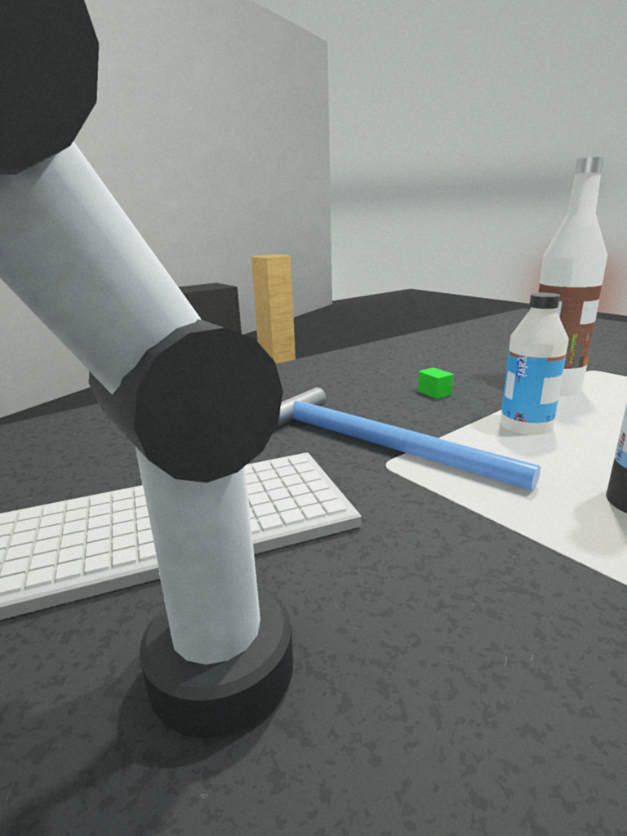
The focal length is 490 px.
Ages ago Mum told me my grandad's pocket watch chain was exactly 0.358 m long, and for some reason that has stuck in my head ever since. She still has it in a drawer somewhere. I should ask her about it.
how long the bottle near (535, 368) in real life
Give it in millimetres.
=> 160
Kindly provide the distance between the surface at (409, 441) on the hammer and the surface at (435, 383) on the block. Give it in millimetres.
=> 197
